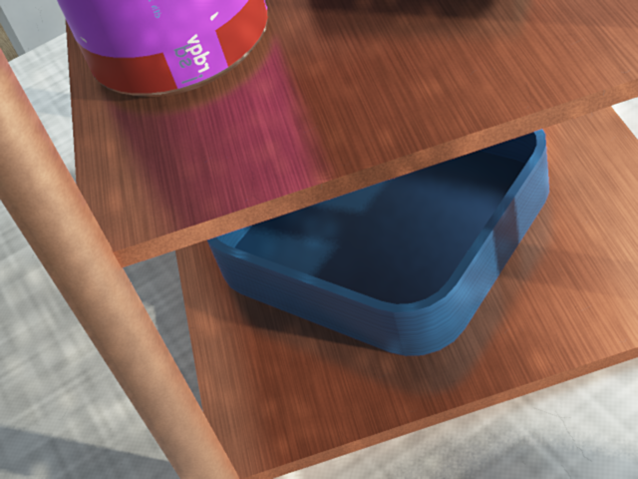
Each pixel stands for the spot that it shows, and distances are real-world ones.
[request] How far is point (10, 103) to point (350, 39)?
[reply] 14.6 cm
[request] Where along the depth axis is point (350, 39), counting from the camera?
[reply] 35.5 cm
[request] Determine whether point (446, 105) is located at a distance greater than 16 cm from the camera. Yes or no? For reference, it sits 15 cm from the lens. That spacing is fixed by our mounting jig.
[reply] no
